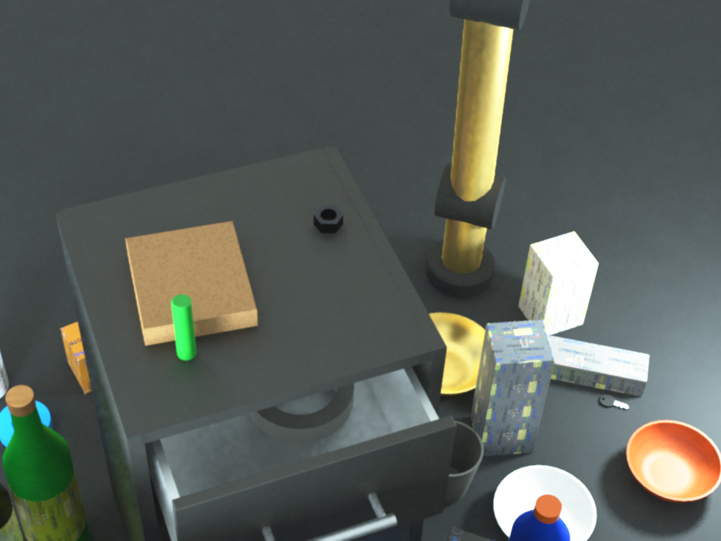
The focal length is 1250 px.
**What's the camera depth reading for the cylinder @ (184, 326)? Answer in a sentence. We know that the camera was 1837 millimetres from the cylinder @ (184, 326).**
In camera coordinates, the cylinder @ (184, 326) has a depth of 1837 millimetres.

